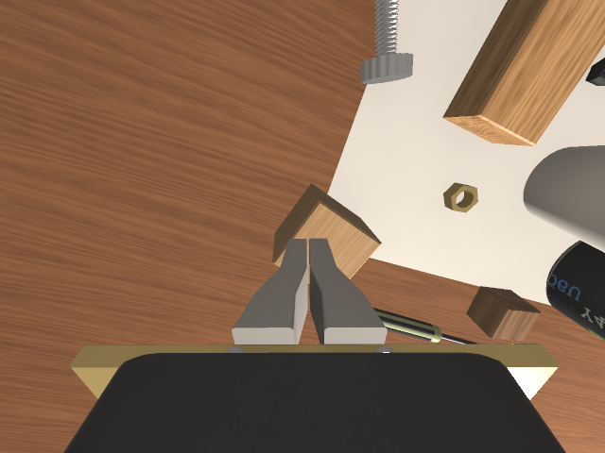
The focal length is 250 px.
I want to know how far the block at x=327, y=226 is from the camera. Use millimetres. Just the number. 120
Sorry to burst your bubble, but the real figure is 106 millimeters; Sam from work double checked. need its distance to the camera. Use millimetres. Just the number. 106
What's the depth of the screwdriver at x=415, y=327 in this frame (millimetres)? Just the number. 164
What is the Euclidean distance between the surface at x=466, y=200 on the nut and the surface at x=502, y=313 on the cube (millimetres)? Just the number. 72
